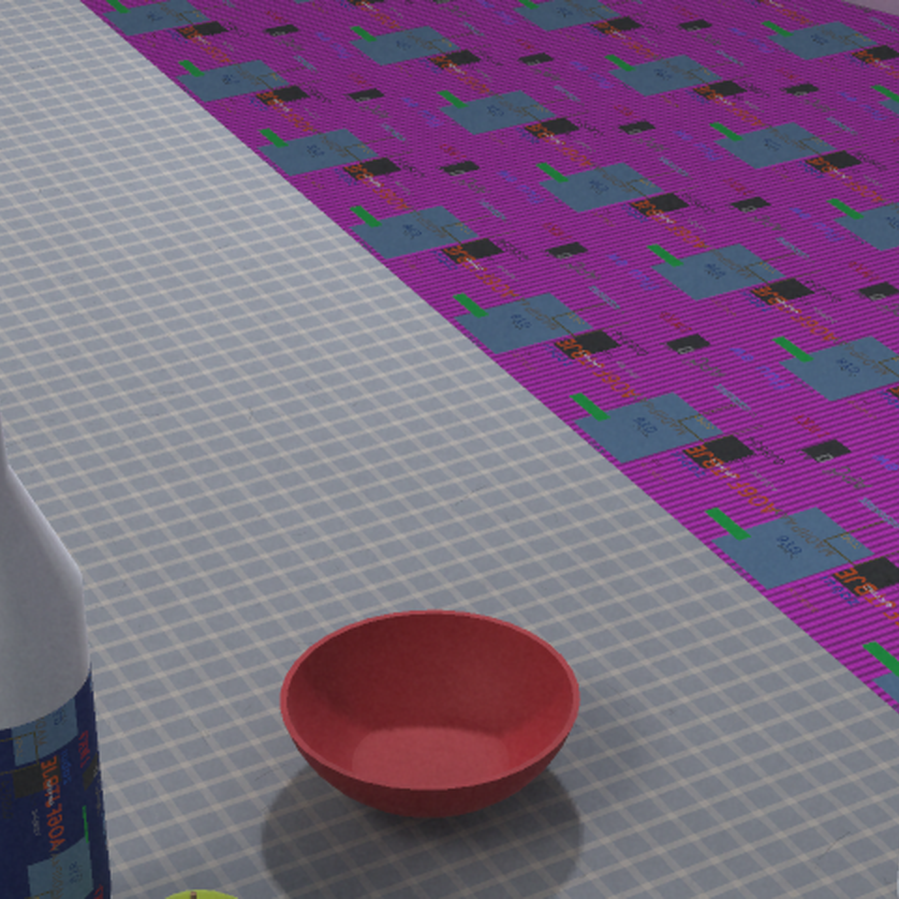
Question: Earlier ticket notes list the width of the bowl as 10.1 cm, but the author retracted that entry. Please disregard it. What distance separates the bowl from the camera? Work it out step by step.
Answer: Actual size ≈ 12.8 cm
Opposite edges: (281, 714), (575, 714)
Apparent size = 575 − 281 = 294 px
Focal length ≈ 2560 px
Distance = focal length × actual size ÷ apparent size = 2560 × 12.8 ÷ 294 = 111.5 cm
